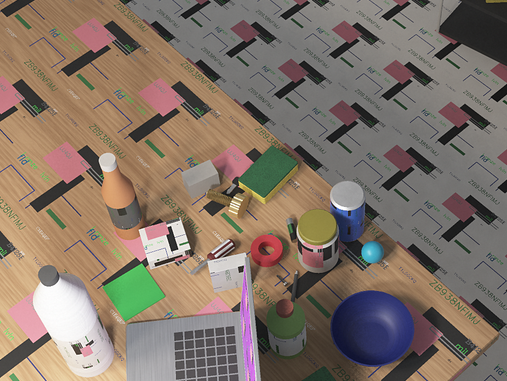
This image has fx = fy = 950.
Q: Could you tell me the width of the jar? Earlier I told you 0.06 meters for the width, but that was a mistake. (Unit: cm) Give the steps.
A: Depth ≈ 174.3 cm
Opposite edges: (297, 240), (338, 240)
Apparent size = 338 - 297 = 41 px
Physical size = depth × apparent size / focal length = 174.3 × 41 / 950 = 7.5 cm
